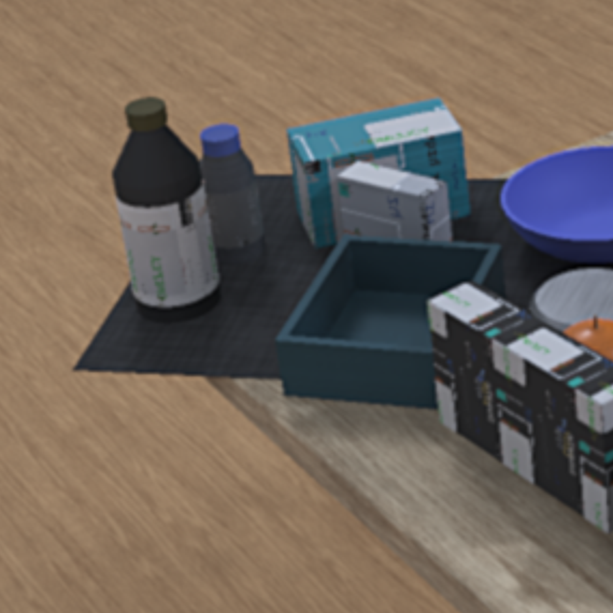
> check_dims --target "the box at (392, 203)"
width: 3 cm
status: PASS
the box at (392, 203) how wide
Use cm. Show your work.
Real size = 3.0 cm (given)
No estimate is needed, so the answer is 3.0 cm.
